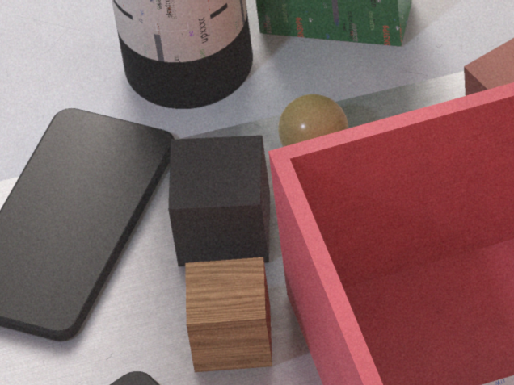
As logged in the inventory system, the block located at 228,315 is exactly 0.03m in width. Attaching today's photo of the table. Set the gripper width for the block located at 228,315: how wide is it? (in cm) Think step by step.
Real size ≈ 3.0 cm (given)
Answer: 3.0 cm
